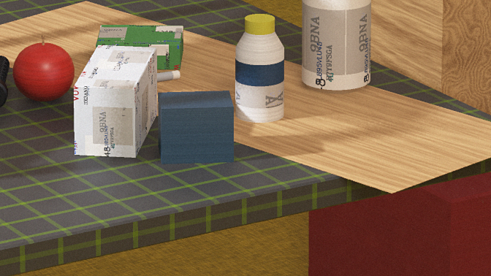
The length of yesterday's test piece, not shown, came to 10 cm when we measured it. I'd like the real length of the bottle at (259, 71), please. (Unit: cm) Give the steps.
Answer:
Distance ≈ 308.0 cm
Edges: (259, 14), (259, 122)
Span in the image = 122 − 14 = 108 px
Focal length ≈ 3090 px
Physical span = distance × span in the image ÷ focal length = 308.0 × 108 ÷ 3090 = 10.8 cm
